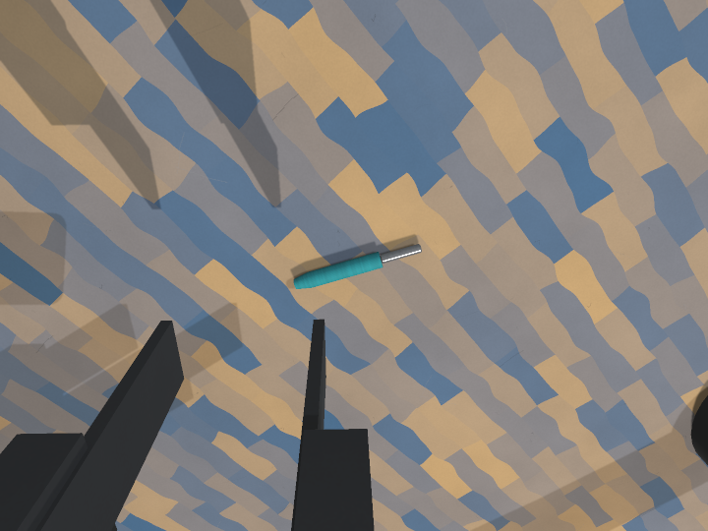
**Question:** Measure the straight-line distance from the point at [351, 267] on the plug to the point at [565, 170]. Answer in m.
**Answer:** 0.097m

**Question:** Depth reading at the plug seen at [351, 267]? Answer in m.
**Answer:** 0.19m

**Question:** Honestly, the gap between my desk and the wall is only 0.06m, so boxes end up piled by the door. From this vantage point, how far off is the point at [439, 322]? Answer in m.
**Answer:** 0.211m

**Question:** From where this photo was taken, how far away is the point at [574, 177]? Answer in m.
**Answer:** 0.184m

